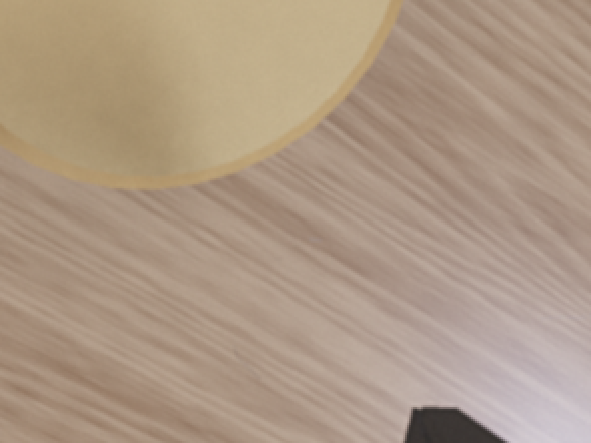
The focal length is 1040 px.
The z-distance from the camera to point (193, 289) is 9 inches.
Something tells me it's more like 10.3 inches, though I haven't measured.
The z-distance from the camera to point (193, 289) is 9 inches.
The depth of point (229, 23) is 6.7 inches.
